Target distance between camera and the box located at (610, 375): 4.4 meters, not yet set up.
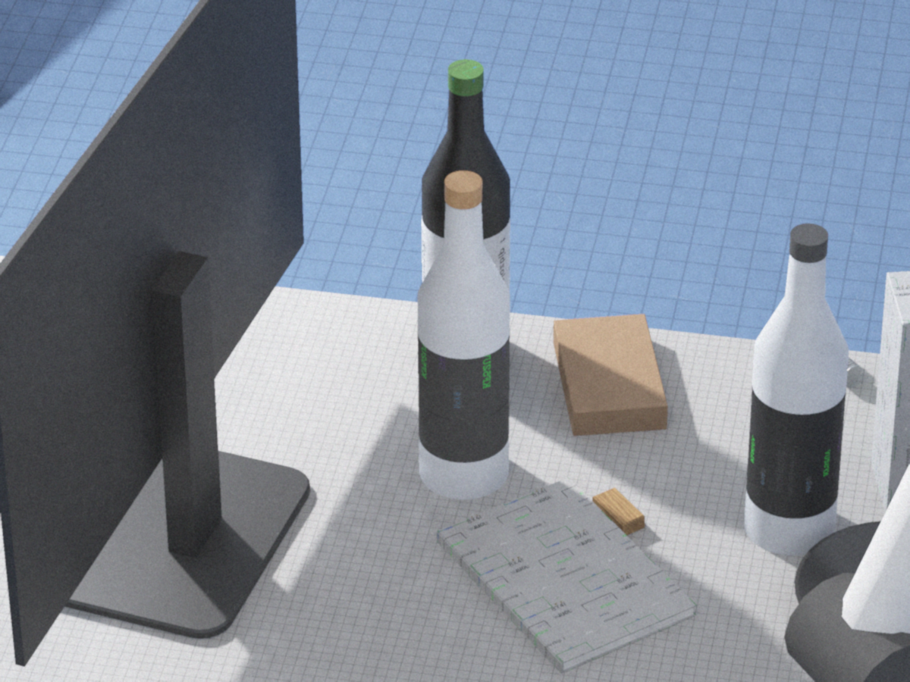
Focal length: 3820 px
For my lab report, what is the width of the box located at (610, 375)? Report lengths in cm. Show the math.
Distance from the camera ~ 330.0 cm
Opposite edges: (561, 378), (658, 371)
Span in the image = sqrt((658 - 561)**2 + (378 - 371)**2) = 97 px
Real span = distance from the camera * span in the image / focal length = 330.0 * 97 / 3820 = 8.4 cm
